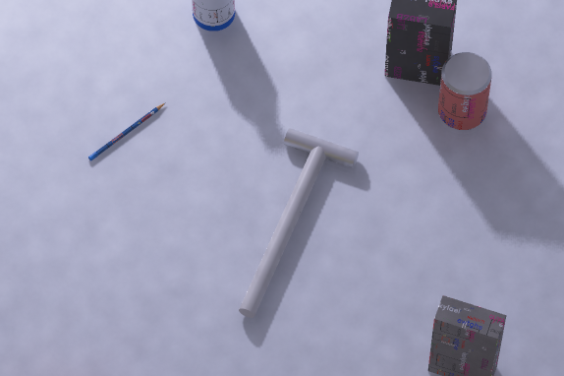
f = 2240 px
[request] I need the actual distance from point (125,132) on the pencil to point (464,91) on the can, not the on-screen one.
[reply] Straight line: 0.51 meters.
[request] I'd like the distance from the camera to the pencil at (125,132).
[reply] About 3.37 meters.
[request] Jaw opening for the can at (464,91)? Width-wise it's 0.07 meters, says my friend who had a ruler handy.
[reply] The stated value is 0.07 meters.
